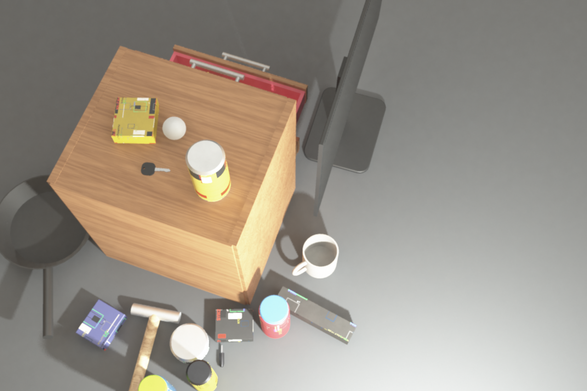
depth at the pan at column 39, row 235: 1.67m
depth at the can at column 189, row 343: 1.54m
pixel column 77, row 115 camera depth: 1.81m
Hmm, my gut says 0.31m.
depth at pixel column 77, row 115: 1.81m
